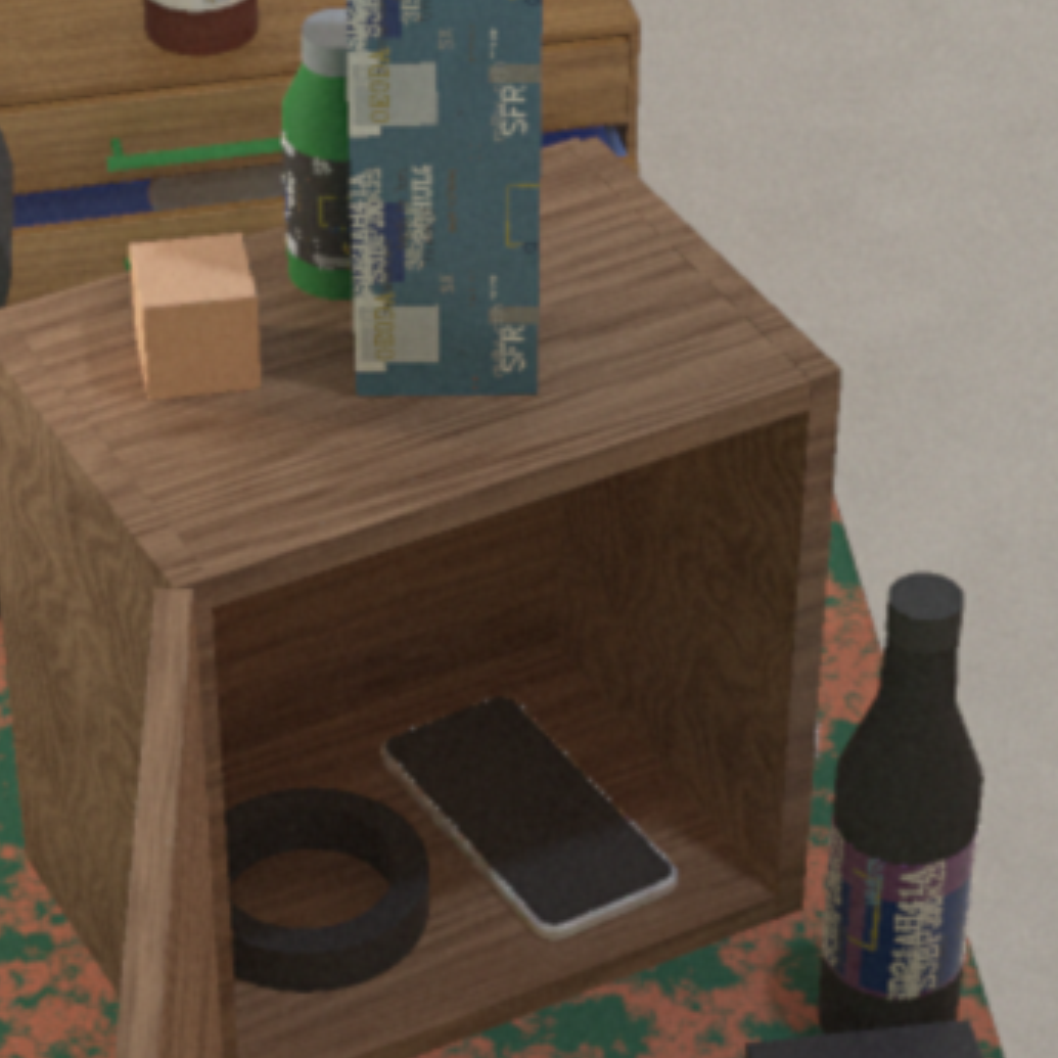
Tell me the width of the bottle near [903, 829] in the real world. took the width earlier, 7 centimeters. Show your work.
True size: about 7.0 cm (as stated)
So the width is 7.0 cm.
